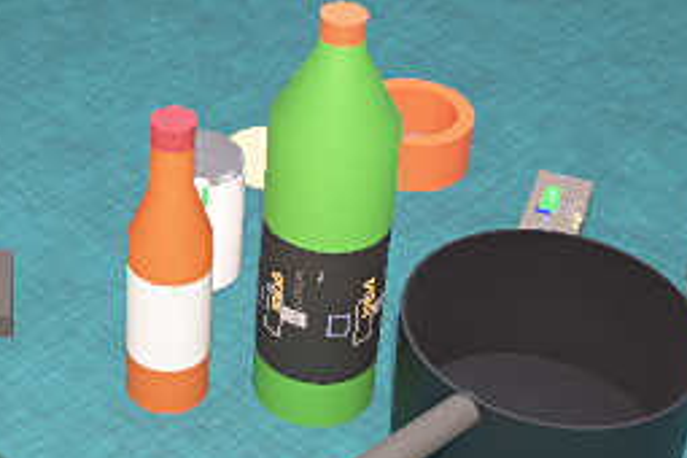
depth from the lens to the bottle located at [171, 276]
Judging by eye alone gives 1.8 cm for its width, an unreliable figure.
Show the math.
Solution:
Actual size ≈ 5.6 cm
Edges: (127, 261), (211, 261)
Size in pixels = 211 - 127 = 84 px
Focal length ≈ 1640 px
Distance = focal length * actual size / size in pixels = 1640 * 5.6 / 84 = 109.3 cm
